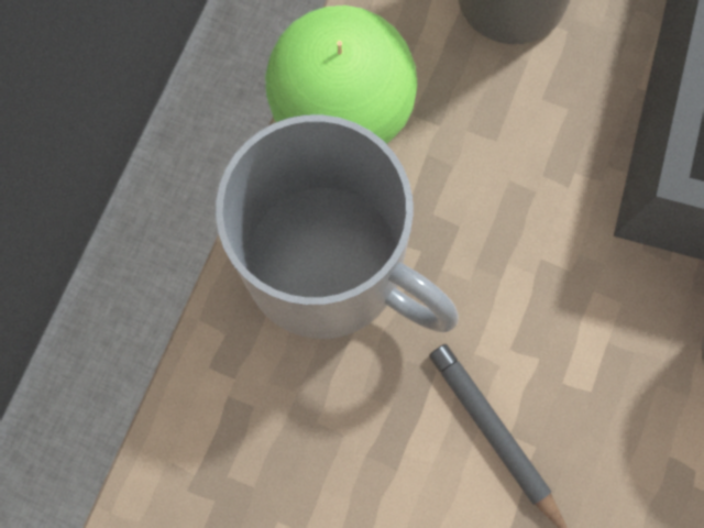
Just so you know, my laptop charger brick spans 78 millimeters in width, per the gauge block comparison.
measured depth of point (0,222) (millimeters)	1017
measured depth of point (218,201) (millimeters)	404
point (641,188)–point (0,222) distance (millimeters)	768
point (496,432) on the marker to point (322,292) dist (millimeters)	117
